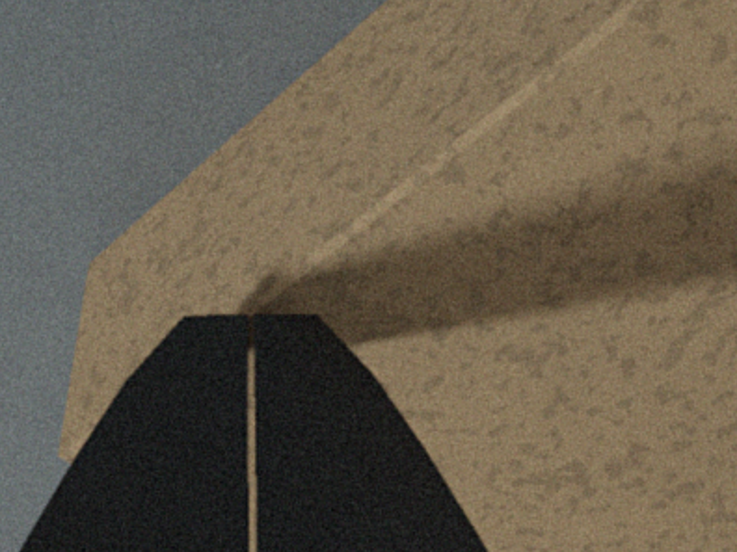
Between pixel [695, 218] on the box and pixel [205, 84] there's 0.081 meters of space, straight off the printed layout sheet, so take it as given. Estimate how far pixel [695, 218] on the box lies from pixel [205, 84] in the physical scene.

0.081 meters

